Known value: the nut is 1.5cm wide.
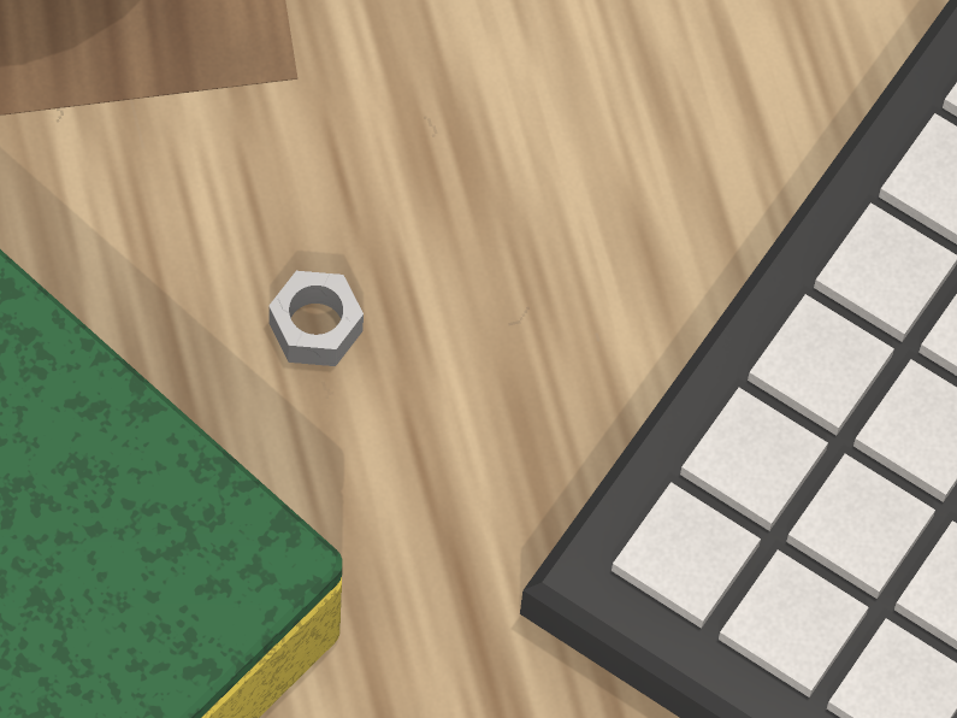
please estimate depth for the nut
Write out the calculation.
Real size = 1.5 cm (given)
Endpoints: (269, 314), (363, 322)
Apparent size = sqrt((363 - 269)**2 + (322 - 314)**2) = 94 px
Focal length ~ 4720 px
Depth = focal length * real size / apparent size = 4720 * 1.5 / 94 = 75.3 cm
